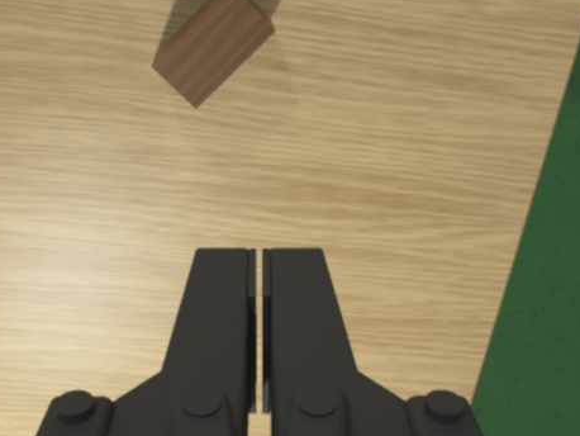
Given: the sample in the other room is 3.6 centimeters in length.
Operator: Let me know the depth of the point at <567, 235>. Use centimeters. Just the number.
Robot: 126.4
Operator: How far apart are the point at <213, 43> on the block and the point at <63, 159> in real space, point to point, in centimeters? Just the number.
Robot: 9.7
